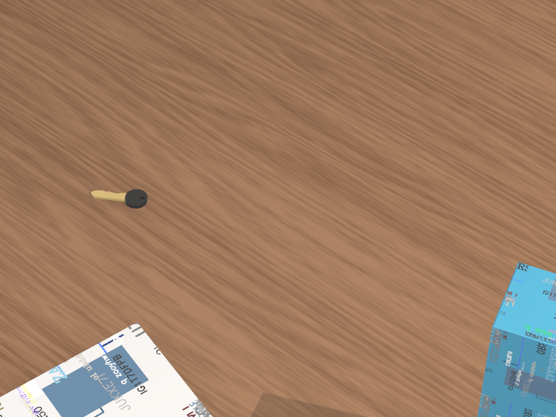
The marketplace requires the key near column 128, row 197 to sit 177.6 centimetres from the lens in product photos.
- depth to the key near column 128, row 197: 130 centimetres
